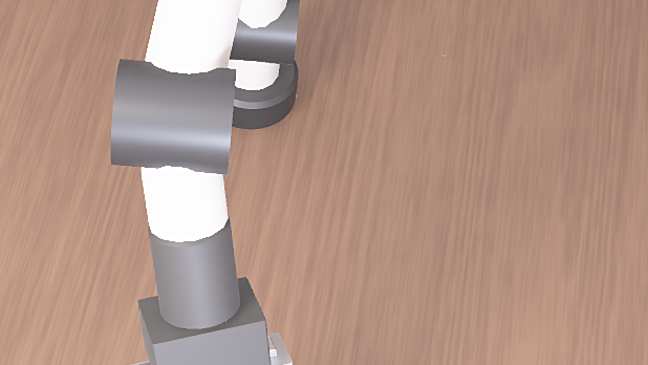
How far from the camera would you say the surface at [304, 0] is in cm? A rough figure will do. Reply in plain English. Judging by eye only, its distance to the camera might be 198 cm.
Relative to the camera, the surface at [304, 0] sits at a depth of 150 cm.
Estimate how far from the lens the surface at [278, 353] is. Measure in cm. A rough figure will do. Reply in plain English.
The z-distance from the camera to the surface at [278, 353] is 104 cm.
